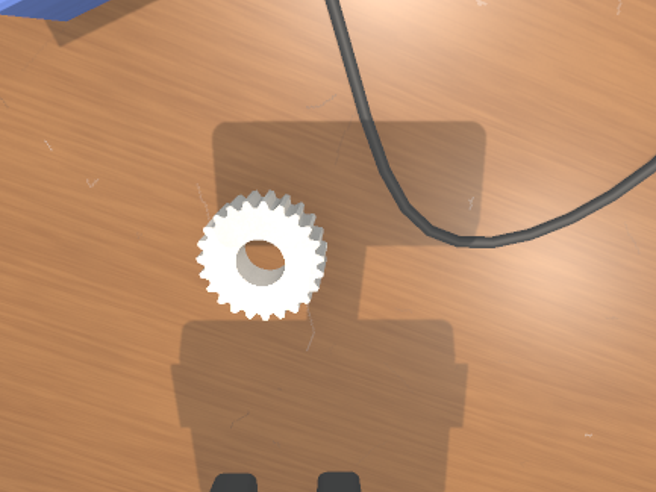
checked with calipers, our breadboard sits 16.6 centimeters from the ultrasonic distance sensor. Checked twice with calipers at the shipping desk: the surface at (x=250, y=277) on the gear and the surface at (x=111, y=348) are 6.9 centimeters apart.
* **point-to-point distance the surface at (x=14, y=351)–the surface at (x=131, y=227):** 7.4 centimeters
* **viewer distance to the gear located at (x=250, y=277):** 18.1 centimeters
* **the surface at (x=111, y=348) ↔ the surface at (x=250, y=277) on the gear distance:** 6.9 centimeters
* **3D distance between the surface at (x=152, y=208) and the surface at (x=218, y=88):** 4.7 centimeters
